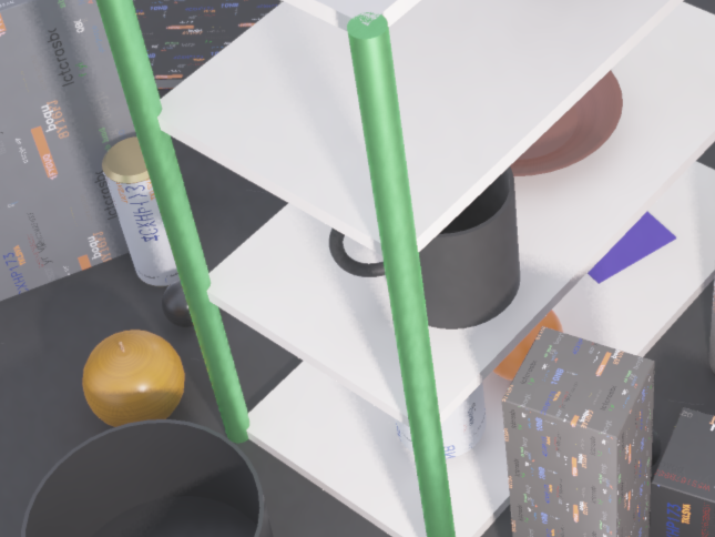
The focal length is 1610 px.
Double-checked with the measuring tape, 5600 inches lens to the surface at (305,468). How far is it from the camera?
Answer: It looks closer to 48.4 inches, so I'd double-check that 5600 inches.
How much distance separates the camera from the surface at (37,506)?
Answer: 44.9 inches
